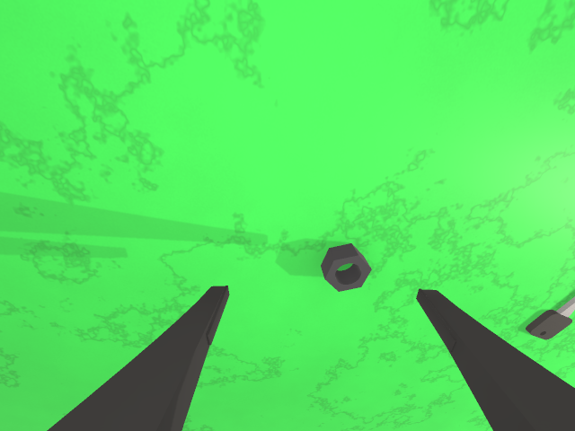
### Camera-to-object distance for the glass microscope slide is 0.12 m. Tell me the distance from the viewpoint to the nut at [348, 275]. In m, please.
0.115

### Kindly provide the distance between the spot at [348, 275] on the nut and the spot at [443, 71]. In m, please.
0.091

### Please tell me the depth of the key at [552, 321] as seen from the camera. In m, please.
0.144

